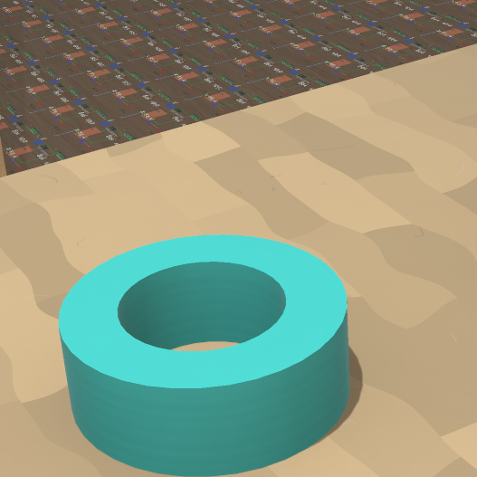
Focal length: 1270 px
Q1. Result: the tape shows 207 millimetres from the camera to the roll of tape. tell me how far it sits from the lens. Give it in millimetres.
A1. 207 millimetres.

